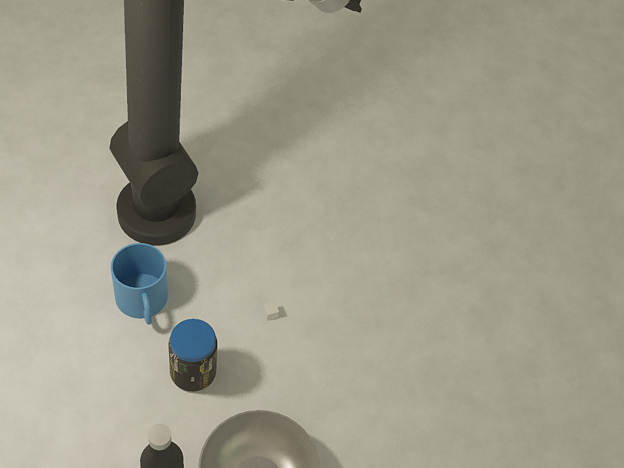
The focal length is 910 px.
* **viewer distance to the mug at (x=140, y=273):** 1.6 metres
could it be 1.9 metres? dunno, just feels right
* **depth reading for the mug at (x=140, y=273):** 1.6 metres
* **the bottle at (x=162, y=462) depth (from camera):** 1.2 metres
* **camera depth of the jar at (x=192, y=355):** 1.4 metres
